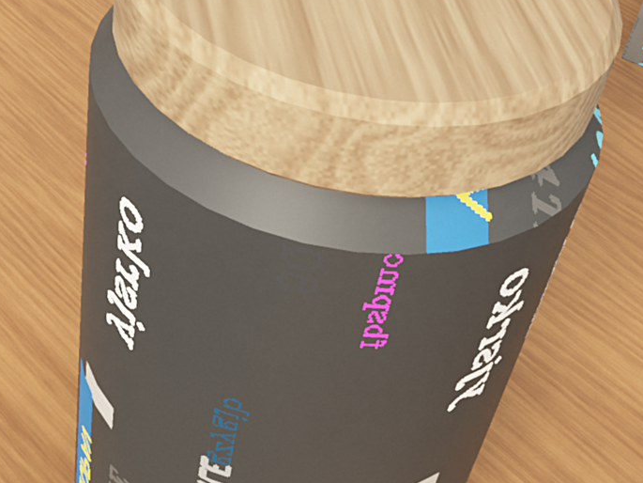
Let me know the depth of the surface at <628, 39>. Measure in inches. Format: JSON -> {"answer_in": 15.5}
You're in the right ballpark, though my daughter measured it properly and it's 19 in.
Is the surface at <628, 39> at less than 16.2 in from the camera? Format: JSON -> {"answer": false}
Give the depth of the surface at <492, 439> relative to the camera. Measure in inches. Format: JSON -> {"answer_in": 13.1}
